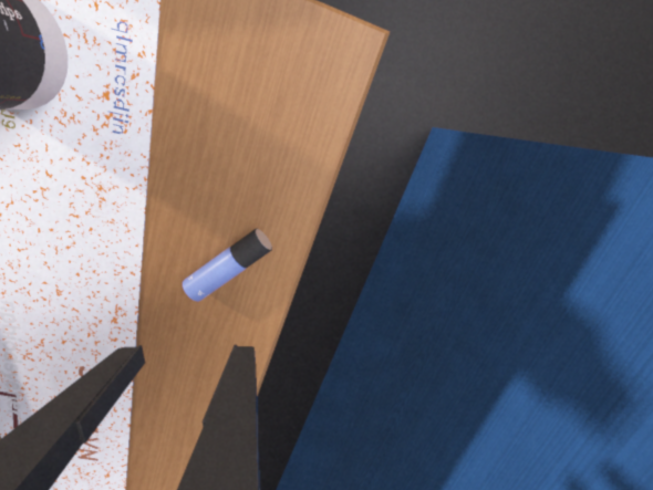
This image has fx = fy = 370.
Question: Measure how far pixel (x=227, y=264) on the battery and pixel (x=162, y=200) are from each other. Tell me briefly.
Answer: A straight line from pixel (x=227, y=264) on the battery to pixel (x=162, y=200) would be 4.8cm long.

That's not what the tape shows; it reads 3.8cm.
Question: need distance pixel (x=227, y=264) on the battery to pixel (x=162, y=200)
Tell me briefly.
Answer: Between pixel (x=227, y=264) on the battery and pixel (x=162, y=200), the distance is 3.8cm.

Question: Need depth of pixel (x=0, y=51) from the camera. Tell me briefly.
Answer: Relative to the camera, pixel (x=0, y=51) sits at a depth of 10.6cm.

